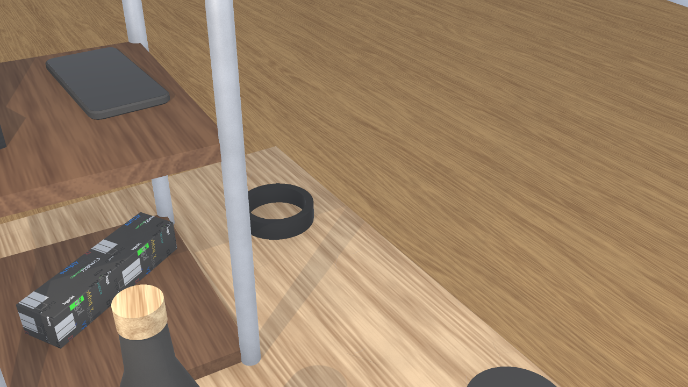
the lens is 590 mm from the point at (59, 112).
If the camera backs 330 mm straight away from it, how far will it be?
920 mm

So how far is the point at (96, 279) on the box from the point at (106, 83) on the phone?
204 mm

